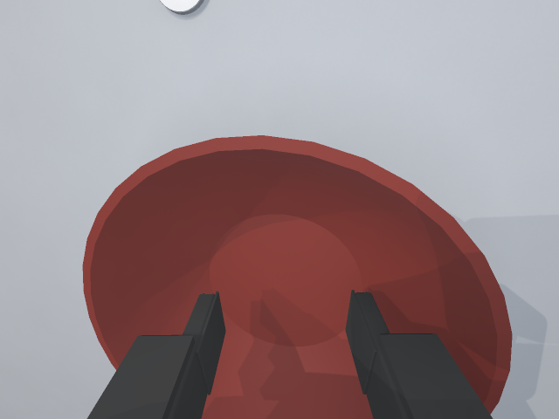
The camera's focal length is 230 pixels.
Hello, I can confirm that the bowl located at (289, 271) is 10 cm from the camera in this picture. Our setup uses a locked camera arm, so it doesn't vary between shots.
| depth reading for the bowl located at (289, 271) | 10 cm |
